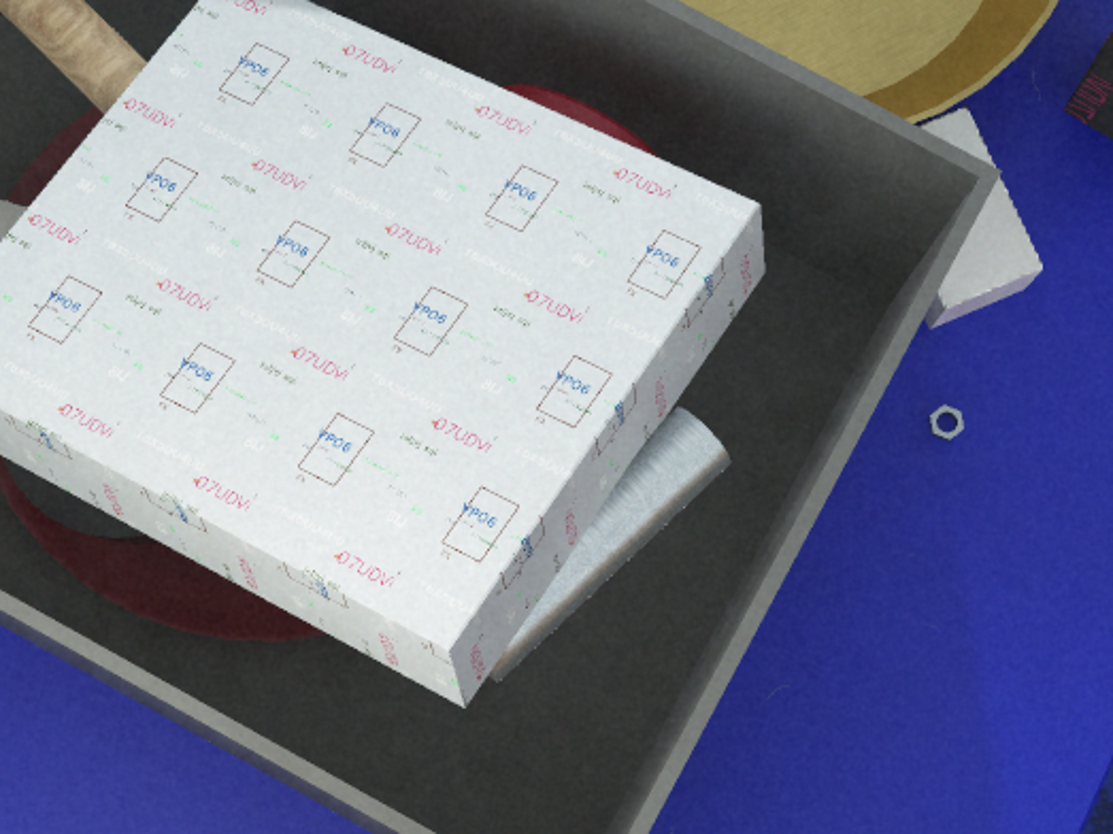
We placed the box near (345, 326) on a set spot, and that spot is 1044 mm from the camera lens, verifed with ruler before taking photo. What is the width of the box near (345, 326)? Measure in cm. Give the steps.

Depth = 104.4 cm (your figure)
Edge pixels: (69, 159), (626, 463)
Size in the image = sqrt((626 - 69)^2 + (463 - 159)^2) = 635 px
Focal length ≈ 3020 px
Real size = depth * size in the image / focal length = 104.4 * 635 / 3020 = 22.0 cm
